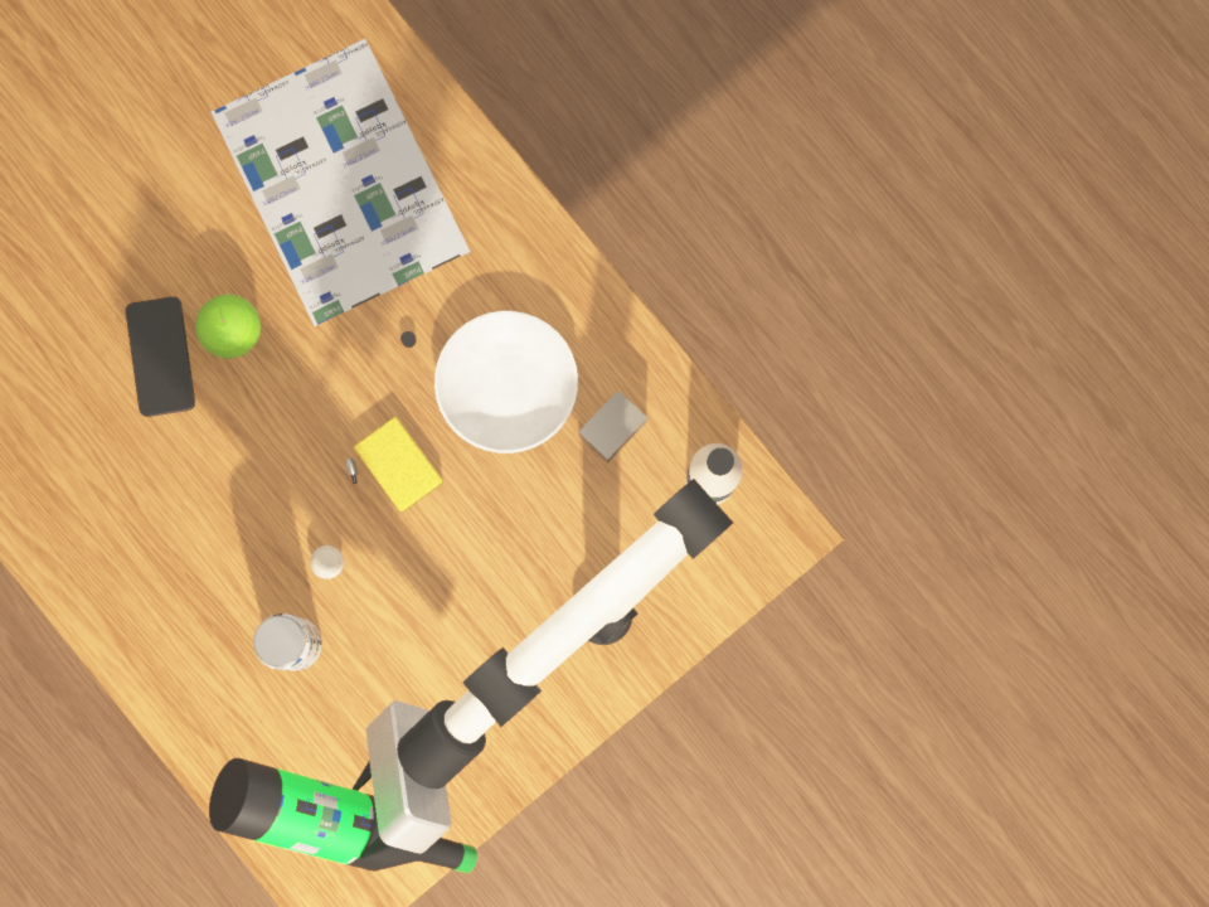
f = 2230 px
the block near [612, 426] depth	2.65 m.
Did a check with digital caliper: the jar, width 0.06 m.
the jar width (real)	0.06 m.
